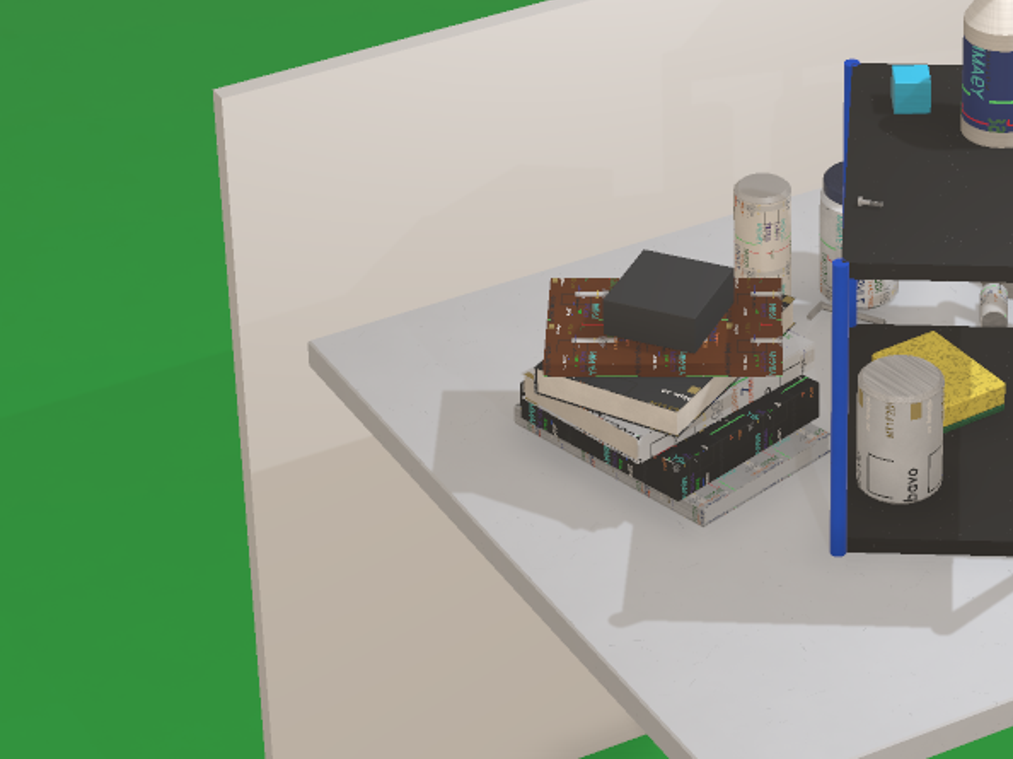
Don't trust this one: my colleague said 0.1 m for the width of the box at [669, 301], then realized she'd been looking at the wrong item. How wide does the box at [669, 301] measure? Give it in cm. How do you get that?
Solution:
Distance: about 357.2 cm
Endpoints: (612, 290), (725, 312)
Size in pixels = sqrt((725 - 612)^2 + (312 - 290)^2) = 115 px
Focal length: about 4130 px
Real size = distance * size in pixels / focal length = 357.2 * 115 / 4130 = 9.9 cm
